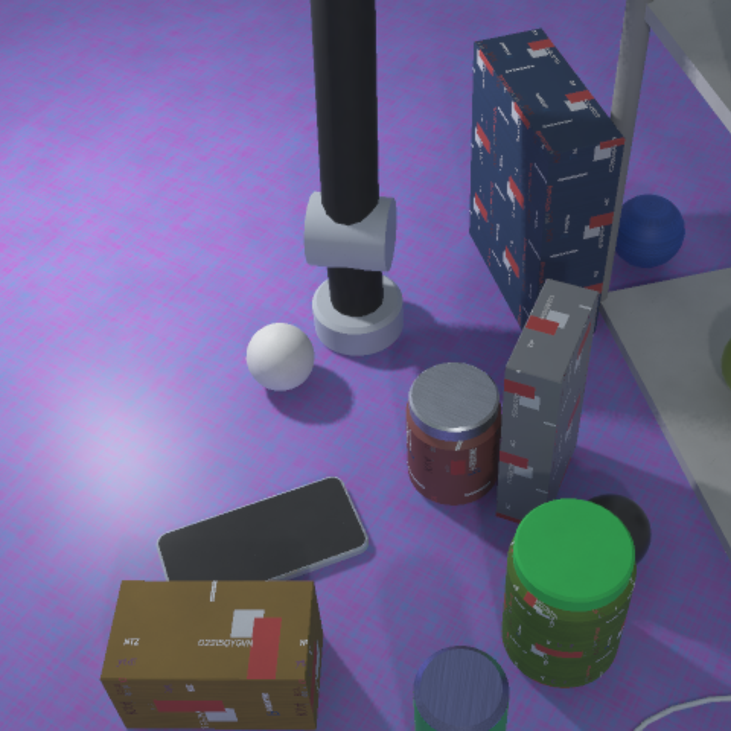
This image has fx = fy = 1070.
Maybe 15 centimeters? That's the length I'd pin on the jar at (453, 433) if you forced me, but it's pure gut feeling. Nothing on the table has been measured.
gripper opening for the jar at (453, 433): 6.7 centimeters
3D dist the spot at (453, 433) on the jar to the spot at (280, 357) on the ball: 18.2 centimeters
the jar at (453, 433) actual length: 10.9 centimeters
